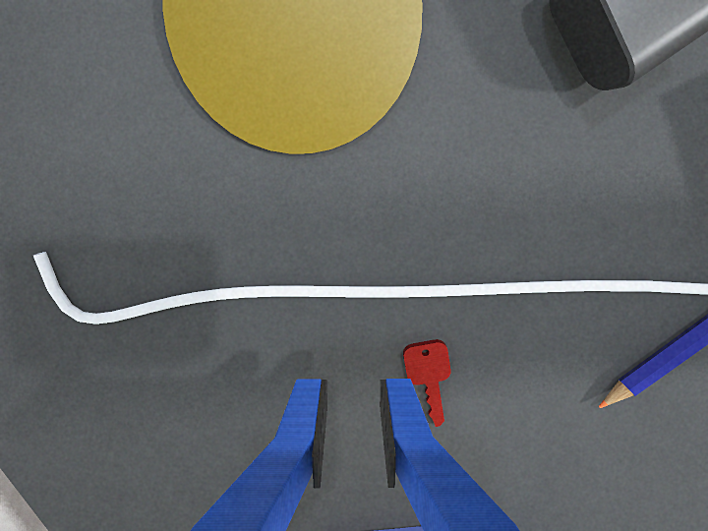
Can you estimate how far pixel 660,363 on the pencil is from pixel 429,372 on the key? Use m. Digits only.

0.117

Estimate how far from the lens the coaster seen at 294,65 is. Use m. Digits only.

0.167

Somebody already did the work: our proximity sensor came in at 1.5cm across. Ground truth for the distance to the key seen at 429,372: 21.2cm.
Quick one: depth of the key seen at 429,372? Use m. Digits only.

0.212

